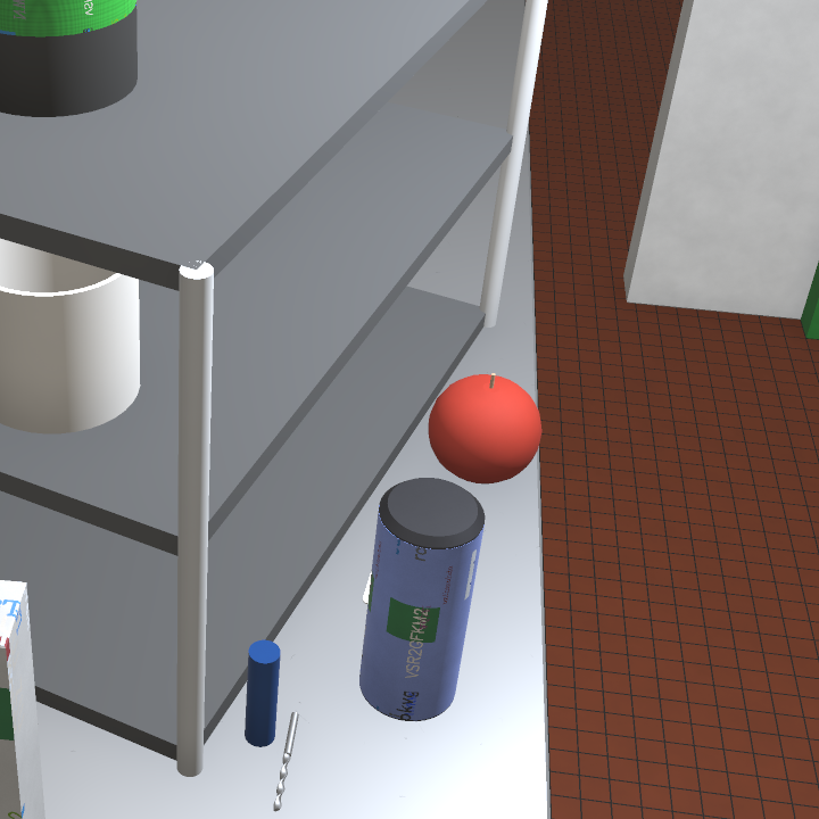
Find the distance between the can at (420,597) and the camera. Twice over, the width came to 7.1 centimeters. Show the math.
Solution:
Real size = 7.1 cm (your figure)
Edge pixels: (368, 593), (470, 605)
Size in pixels = sqrt((470 - 368)^2 + (605 - 593)^2) = 103 px
Focal length ≈ 1470 px
Distance = focal length * real size / size in pixels = 1470 * 7.1 / 103 = 101.3 cm
